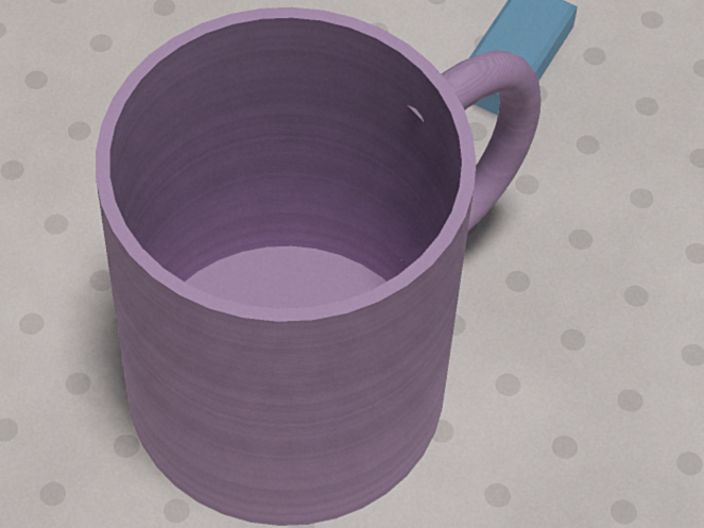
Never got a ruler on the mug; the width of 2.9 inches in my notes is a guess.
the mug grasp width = 3.4 inches
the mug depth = 20.1 inches
